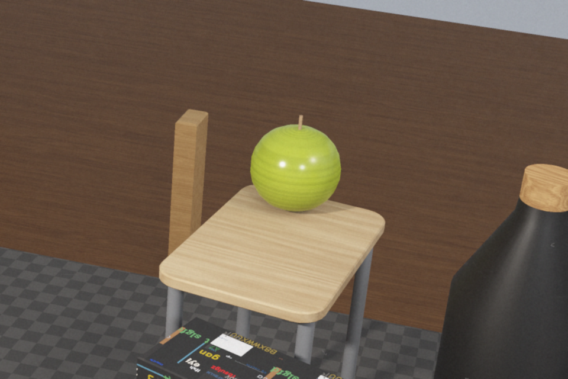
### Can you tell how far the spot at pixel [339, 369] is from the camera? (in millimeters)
948 millimeters

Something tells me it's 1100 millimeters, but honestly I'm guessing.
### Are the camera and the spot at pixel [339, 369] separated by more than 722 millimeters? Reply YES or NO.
YES

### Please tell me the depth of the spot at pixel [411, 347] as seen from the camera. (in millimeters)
992 millimeters

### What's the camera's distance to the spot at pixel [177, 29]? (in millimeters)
4254 millimeters

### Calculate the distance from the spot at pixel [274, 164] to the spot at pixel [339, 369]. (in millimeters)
288 millimeters

